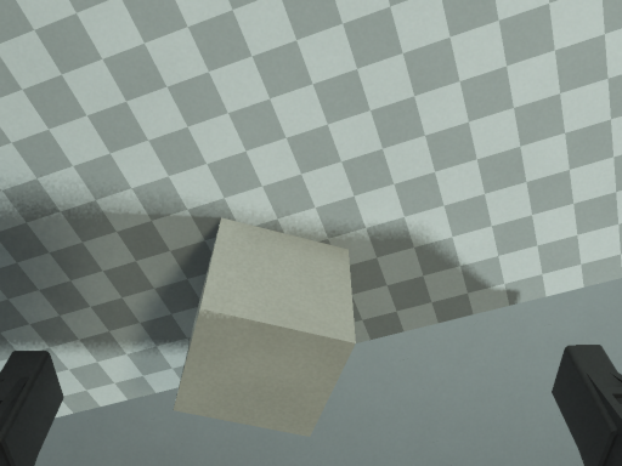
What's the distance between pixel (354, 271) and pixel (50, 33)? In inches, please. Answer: Approximately 3 in.
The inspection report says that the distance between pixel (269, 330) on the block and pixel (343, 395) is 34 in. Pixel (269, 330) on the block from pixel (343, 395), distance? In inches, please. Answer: 34 in.
